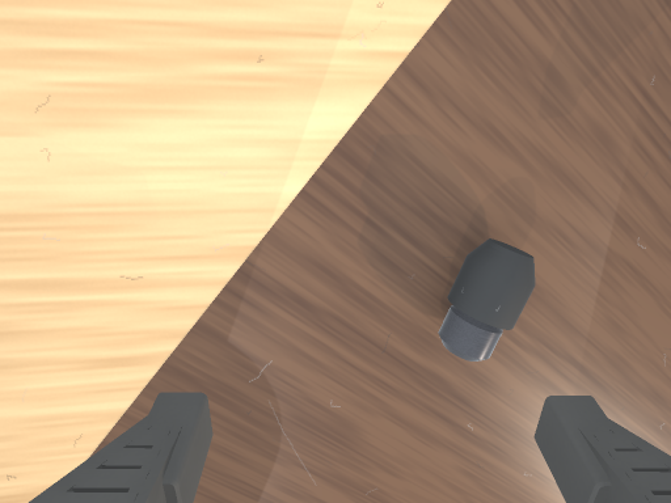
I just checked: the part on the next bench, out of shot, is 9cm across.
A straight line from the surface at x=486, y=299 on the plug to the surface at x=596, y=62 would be 7.5cm long.
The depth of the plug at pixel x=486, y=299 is 12.6cm.
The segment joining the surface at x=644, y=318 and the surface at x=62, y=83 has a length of 19.6cm.
